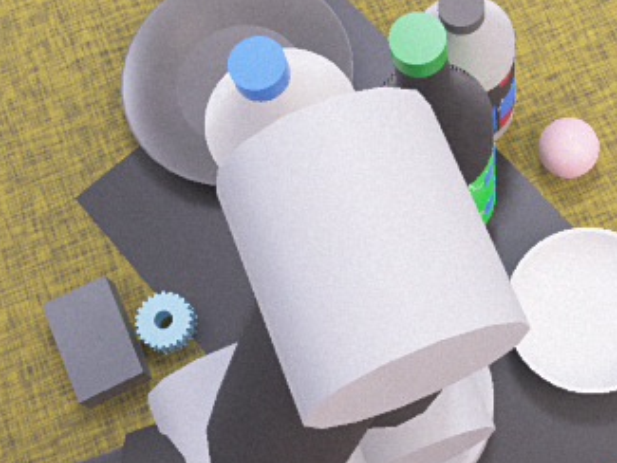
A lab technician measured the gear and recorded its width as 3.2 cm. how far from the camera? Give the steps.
Actual size = 3.2 cm (given)
Edges: (146, 302), (187, 344)
Size in the image = sqrt((187 - 146)**2 + (344 - 302)**2) = 59 px
Focal length ~ 1300 px
Distance = focal length * actual size / size in the image = 1300 * 3.2 / 59 = 70.5 cm
